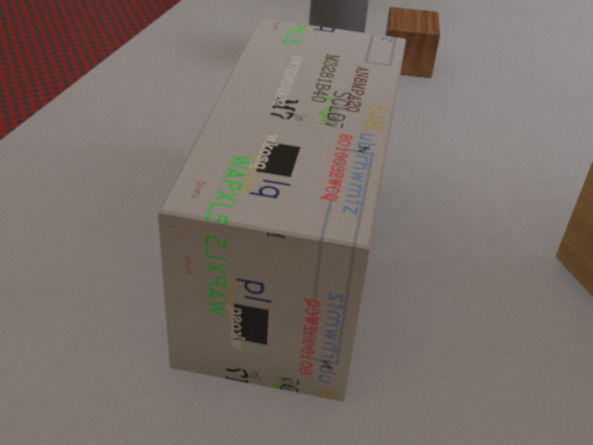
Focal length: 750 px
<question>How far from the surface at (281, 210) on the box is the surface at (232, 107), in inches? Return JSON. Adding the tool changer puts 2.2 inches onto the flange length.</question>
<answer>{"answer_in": 2.3}</answer>
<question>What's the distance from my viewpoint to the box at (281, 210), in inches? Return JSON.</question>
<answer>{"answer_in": 8.6}</answer>
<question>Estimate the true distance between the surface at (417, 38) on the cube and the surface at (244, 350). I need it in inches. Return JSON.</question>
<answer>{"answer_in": 9.2}</answer>
